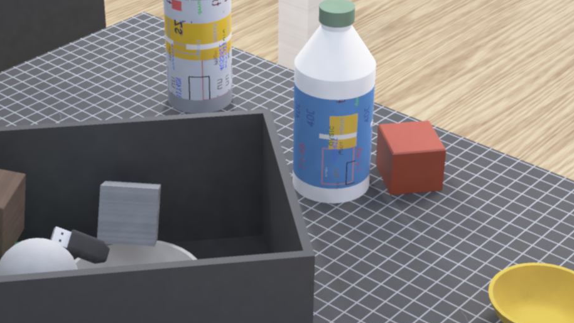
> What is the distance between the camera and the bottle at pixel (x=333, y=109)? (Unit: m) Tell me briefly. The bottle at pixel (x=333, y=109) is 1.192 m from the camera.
1.192 m.
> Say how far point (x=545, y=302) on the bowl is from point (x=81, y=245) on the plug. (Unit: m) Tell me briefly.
0.436 m
